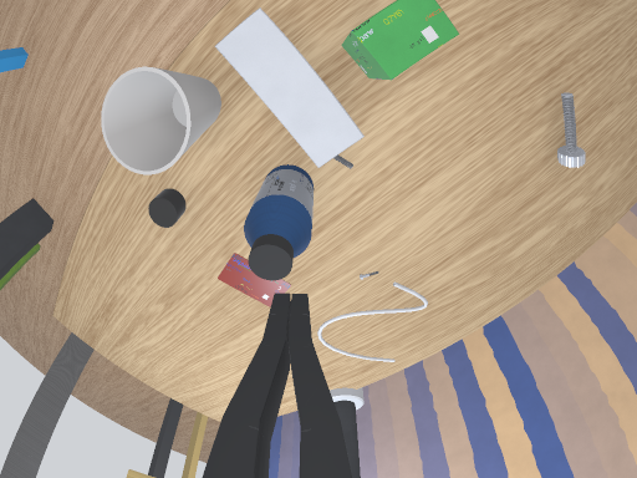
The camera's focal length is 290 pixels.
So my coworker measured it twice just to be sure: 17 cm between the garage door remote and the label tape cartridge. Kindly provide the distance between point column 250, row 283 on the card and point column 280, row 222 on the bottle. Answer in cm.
19
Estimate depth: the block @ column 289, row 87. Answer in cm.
19
